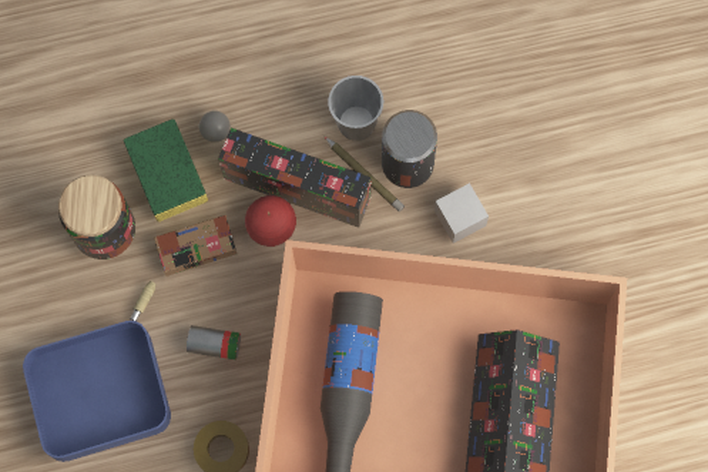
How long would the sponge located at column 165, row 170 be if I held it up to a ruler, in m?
About 0.11 meters.
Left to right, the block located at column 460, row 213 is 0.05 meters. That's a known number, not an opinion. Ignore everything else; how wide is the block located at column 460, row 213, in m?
0.05 meters.
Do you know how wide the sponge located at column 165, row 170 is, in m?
About 0.06 meters.
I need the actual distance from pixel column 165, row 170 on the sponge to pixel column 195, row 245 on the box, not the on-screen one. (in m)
About 0.1 meters.
